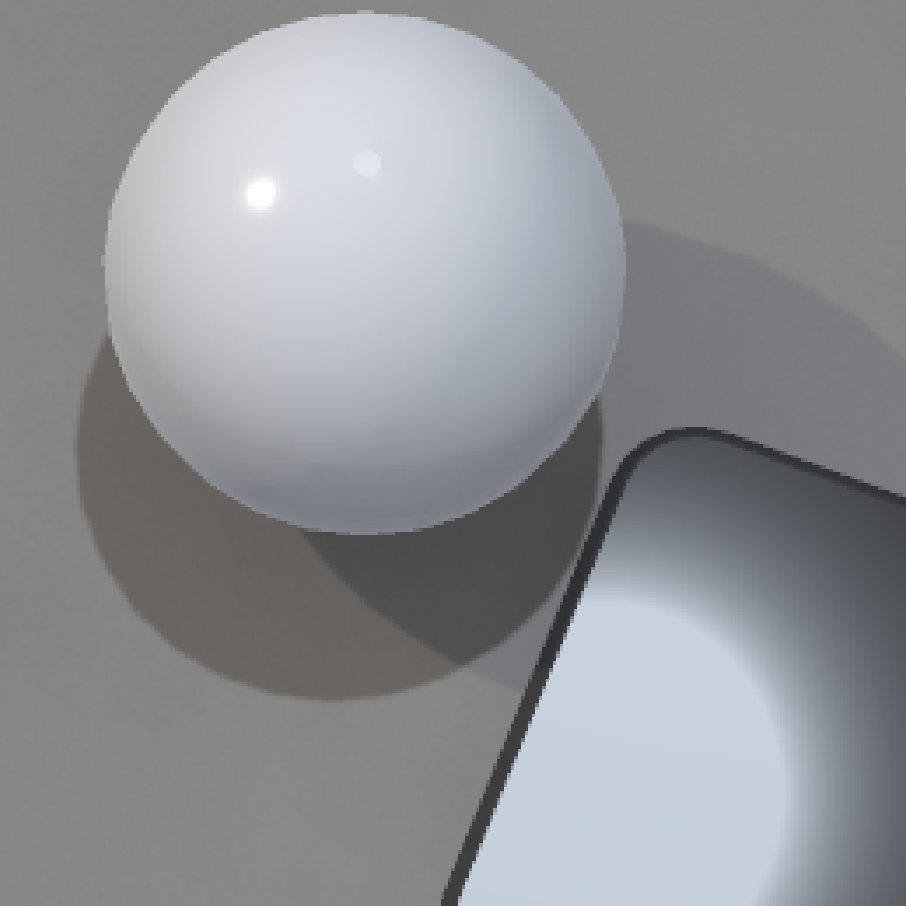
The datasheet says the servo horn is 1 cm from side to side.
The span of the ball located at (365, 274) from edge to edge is 5.5 cm.
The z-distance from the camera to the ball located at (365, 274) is 65 cm.
